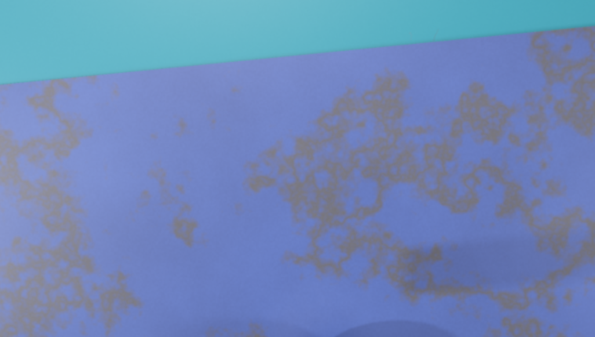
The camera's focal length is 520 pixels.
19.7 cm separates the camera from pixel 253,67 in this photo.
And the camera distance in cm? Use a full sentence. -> Pixel 253,67 sits 19.7 cm from the camera.
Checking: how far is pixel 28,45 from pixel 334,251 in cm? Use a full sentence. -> The vector from pixel 28,45 to pixel 334,251 has a length of 14.1 cm.
